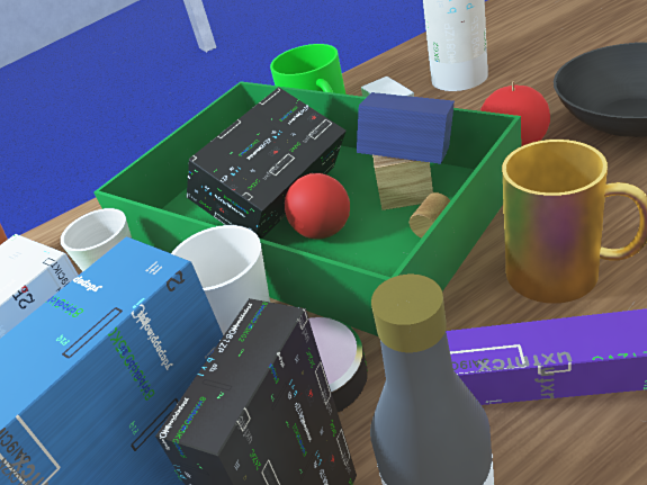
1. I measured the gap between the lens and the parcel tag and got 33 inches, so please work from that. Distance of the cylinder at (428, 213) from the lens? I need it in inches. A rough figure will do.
25
